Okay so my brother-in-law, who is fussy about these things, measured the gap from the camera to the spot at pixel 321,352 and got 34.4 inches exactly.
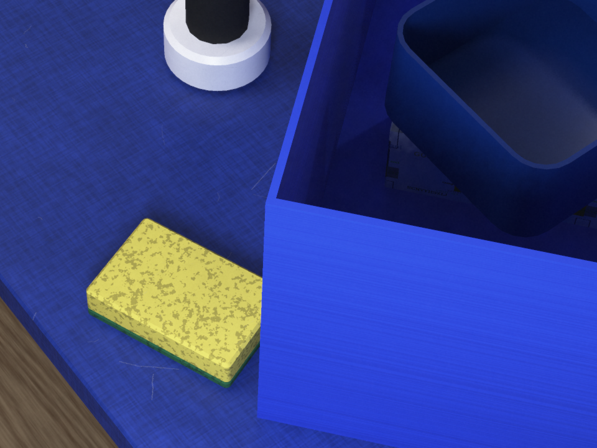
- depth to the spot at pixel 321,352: 34.4 inches.
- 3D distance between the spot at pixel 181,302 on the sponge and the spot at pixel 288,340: 3.7 inches.
